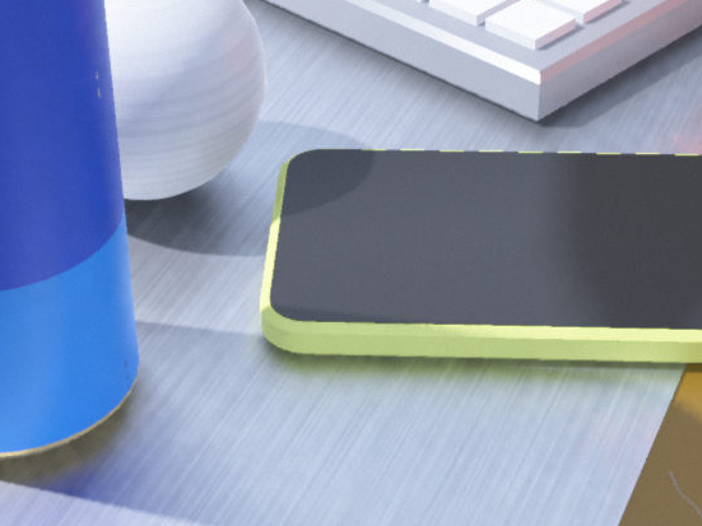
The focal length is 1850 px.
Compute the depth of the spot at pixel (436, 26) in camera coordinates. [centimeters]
Approx. 47 cm
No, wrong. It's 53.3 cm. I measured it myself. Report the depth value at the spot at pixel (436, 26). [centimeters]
53.3 cm
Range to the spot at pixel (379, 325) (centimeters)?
Approx. 42.7 cm
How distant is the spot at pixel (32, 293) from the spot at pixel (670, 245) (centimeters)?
Approx. 16.2 cm
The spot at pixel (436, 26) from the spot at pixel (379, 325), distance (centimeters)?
Approx. 13.5 cm
